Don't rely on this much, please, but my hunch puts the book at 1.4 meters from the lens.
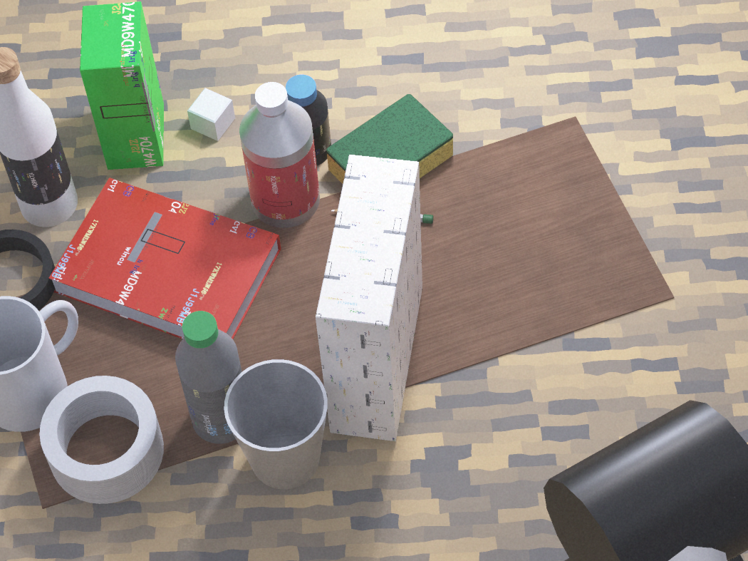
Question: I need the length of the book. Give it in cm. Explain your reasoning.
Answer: Distance ≈ 174.2 cm
Endpoints: (77, 231), (255, 296)
Size in pixels = √((255 - 77)² + (296 - 231)²) = 189 px
Focal length ≈ 1770 px
Actual size = distance · size in pixels / focal length = 174.2 · 189 / 1770 = 18.6 cm
